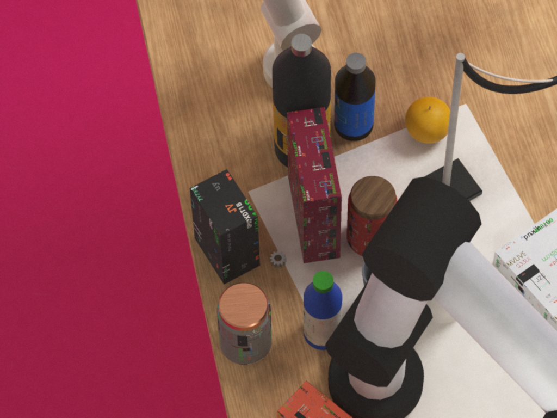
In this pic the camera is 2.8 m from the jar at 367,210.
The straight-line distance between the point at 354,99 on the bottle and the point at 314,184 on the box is 0.18 m.
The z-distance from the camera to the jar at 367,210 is 2.8 m.
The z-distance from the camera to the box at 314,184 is 2.76 m.
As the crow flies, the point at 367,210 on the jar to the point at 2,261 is 1.11 m.
